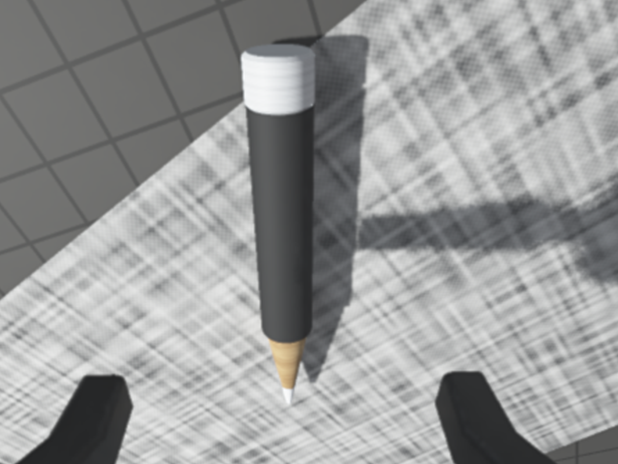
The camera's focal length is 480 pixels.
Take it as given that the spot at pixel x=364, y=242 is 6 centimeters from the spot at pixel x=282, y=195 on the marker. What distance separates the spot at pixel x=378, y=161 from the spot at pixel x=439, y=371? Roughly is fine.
14 centimeters
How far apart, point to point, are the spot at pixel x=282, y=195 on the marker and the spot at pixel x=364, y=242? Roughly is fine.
6 centimeters
